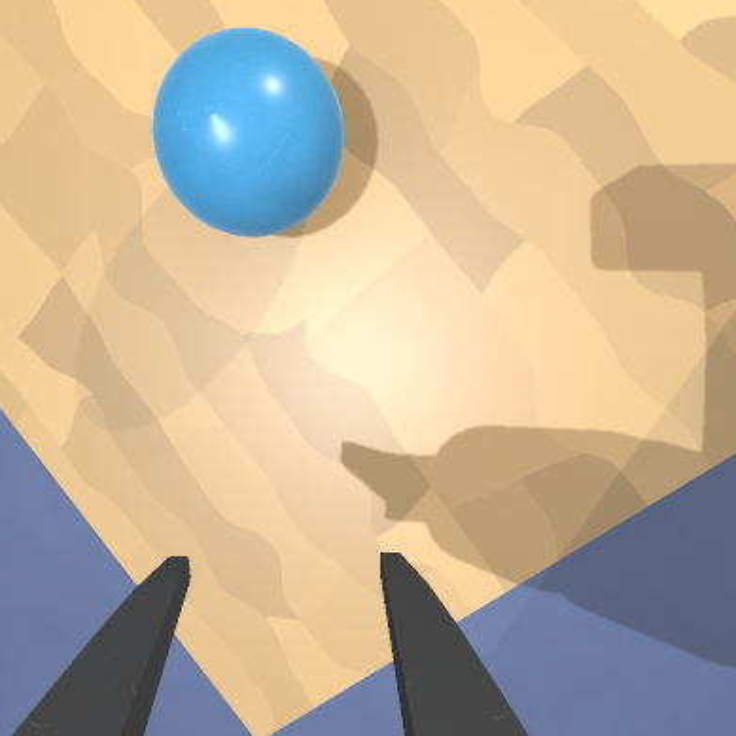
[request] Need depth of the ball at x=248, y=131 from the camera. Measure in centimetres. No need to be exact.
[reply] 16 cm
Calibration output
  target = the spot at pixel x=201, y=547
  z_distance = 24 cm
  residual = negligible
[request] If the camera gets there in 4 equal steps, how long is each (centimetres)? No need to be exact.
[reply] 6 cm
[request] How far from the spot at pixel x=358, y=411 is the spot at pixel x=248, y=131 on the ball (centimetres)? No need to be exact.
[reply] 10 cm
